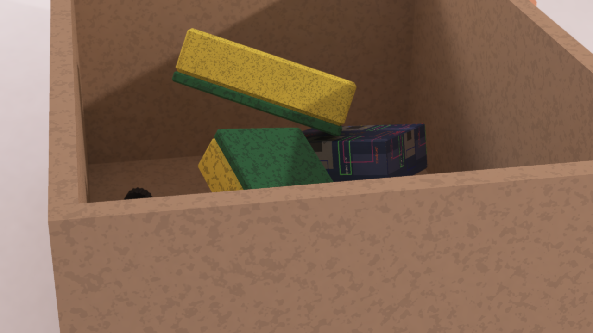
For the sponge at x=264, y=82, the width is 3.2 centimeters.
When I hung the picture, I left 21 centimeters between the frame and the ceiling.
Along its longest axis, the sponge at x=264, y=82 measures 10 centimeters.
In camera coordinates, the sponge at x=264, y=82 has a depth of 60.6 centimeters.
